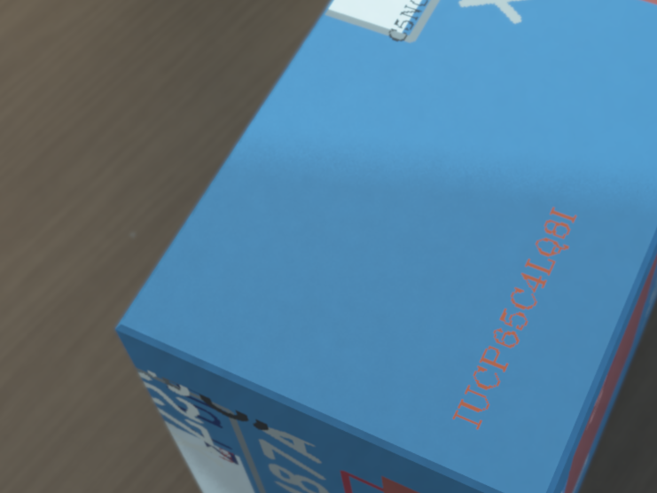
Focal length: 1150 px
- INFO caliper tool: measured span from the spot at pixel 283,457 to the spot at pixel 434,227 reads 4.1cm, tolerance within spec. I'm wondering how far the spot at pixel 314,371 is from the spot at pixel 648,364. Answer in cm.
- ~10.1cm
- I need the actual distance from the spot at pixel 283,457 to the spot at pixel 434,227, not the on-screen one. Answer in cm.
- 4.1cm
